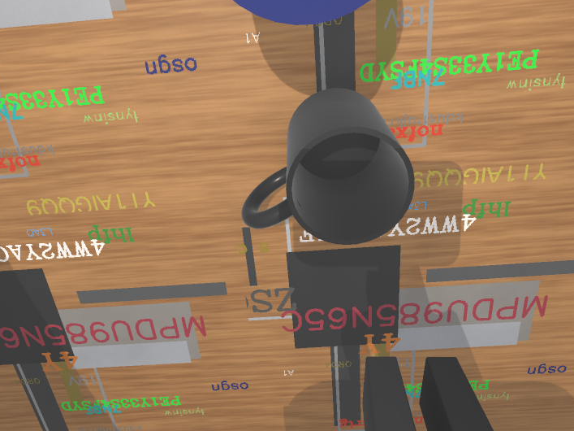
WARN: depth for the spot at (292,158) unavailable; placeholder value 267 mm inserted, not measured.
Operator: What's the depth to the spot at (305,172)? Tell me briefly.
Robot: The distance between the lens and the spot at (305,172) is 321 mm.
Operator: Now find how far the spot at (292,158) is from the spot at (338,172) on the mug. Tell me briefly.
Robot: From the spot at (338,172) on the mug to the spot at (292,158) it is 93 mm.
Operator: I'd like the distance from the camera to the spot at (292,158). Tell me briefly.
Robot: The distance between the lens and the spot at (292,158) is 241 mm.
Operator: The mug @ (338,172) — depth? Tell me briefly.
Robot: The z-distance from the camera to the mug @ (338,172) is 329 mm.
